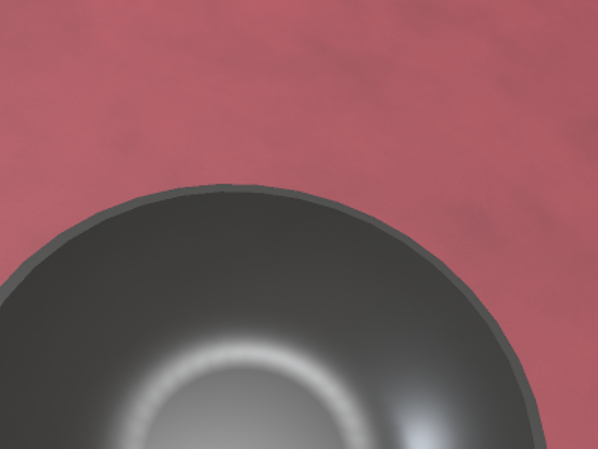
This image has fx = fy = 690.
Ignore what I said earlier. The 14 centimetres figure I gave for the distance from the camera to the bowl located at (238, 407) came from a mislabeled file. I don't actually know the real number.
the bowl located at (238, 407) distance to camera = 18.3 centimetres
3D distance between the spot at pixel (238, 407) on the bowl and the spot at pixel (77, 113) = 13 centimetres
